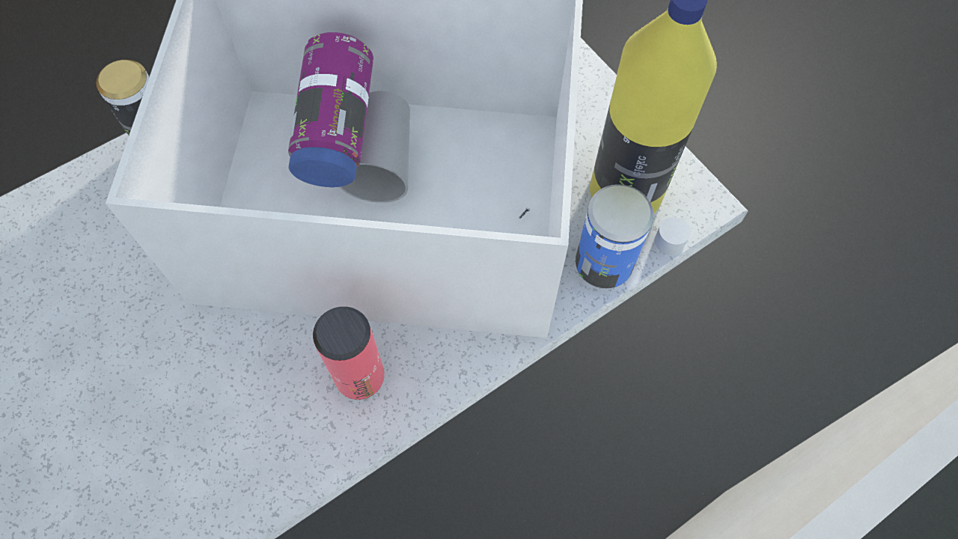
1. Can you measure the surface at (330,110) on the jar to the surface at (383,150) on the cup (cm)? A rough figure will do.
9 cm
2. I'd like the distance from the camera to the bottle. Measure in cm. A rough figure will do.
74 cm
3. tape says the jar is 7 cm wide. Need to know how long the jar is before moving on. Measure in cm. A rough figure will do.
16 cm
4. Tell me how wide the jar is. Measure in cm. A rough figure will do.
7 cm
